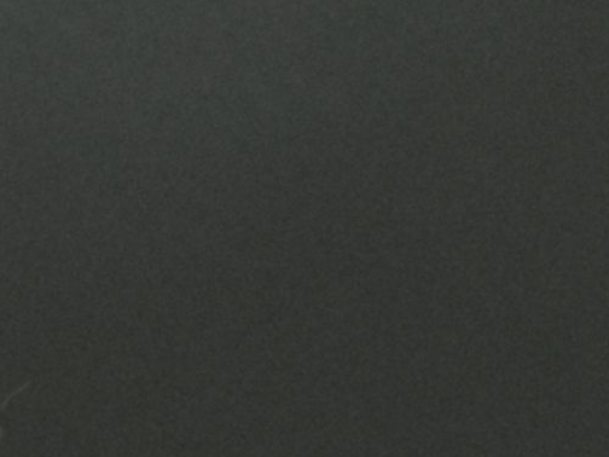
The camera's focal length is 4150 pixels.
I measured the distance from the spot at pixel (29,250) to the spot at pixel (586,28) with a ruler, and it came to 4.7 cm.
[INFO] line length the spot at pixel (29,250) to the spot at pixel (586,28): 4.7 cm
